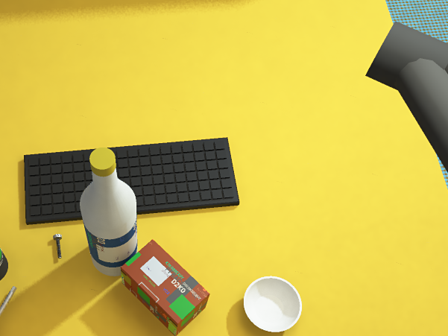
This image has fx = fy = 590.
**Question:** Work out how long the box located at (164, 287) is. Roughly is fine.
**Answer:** About 13 centimeters

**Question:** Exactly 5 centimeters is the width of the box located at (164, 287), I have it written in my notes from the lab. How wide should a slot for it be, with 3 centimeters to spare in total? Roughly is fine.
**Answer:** 8 centimeters

